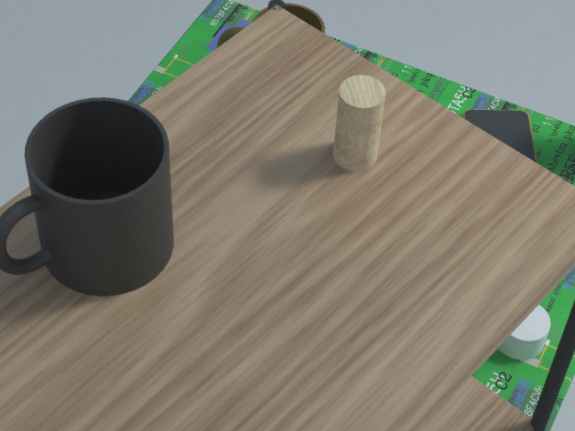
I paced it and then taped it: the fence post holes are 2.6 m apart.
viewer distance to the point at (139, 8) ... 2.694 m
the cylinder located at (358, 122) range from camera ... 0.841 m
